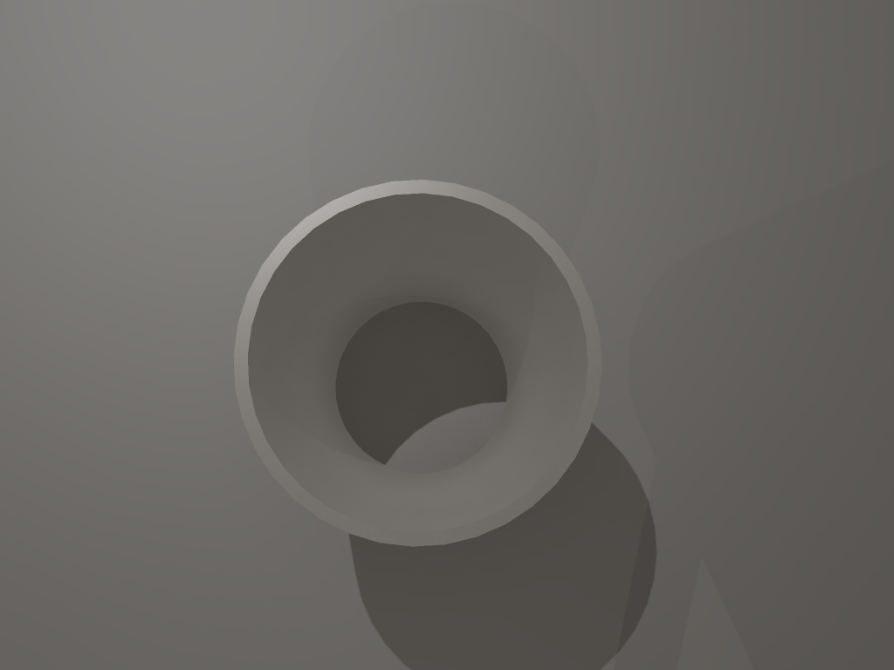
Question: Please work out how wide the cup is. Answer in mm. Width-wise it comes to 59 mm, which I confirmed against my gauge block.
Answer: 59

